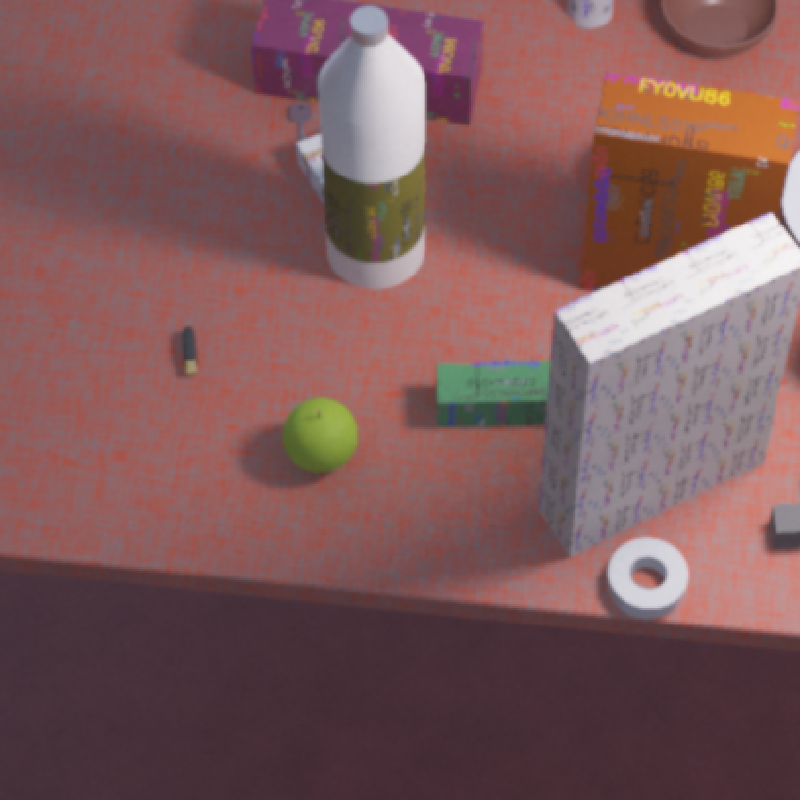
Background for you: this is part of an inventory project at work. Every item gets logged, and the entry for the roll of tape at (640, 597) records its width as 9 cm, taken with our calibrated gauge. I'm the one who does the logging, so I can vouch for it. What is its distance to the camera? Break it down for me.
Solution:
Actual size: about 9.0 cm (given)
Opposite edges: (608, 579), (687, 579)
Apparent size = 687 - 608 = 79 px
Focal length: about 2470 px
Depth = focal length * actual size / apparent size = 2470 * 9.0 / 79 = 281.4 cm
